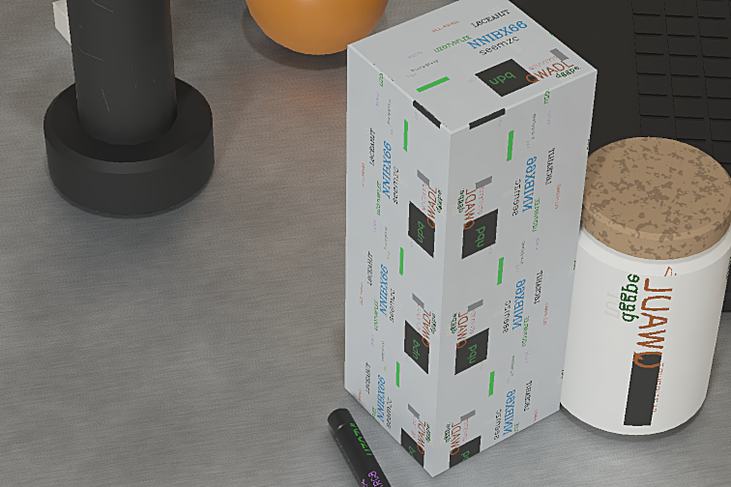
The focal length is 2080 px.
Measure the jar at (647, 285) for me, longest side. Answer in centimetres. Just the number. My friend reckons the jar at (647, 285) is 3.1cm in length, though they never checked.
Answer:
13.9
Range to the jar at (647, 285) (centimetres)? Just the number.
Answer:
91
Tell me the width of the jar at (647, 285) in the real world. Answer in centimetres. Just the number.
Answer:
6.8
